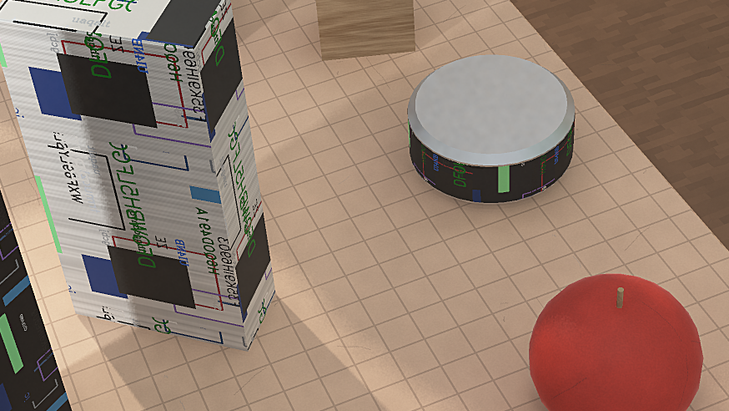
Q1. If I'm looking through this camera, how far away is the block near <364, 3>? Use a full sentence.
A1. Seen from the camera, the block near <364, 3> lies at a depth of 811 millimeters.

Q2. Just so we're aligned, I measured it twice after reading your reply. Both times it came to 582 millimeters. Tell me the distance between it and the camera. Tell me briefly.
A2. The scene depth at the block near <364, 3> is 582 millimeters.

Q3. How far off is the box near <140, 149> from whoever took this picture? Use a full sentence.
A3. In camera coordinates, the box near <140, 149> has a depth of 437 millimeters.

